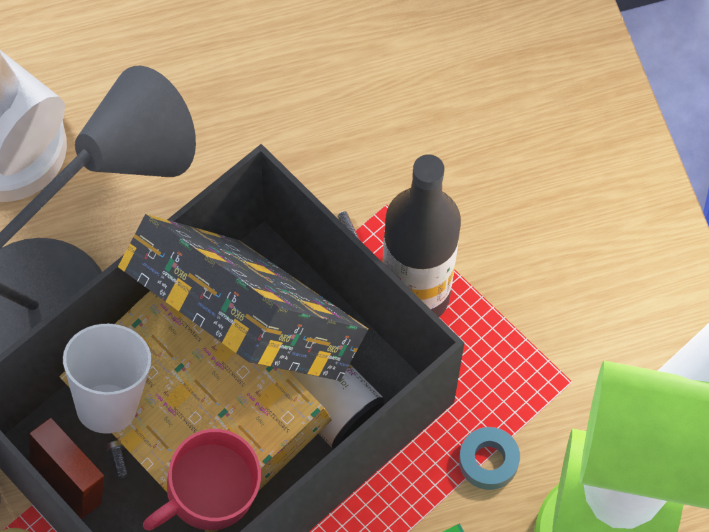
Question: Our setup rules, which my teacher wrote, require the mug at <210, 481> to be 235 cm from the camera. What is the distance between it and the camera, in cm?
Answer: 204 cm.

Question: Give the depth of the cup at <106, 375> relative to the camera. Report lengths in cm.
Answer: 208 cm.

